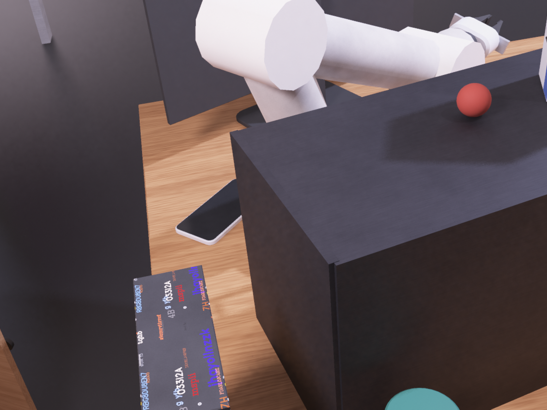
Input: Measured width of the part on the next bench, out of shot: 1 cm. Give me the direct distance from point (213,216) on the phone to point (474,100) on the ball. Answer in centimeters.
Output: The distance is about 47.2 cm.
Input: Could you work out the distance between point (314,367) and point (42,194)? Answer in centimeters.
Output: About 218.3 cm apart.
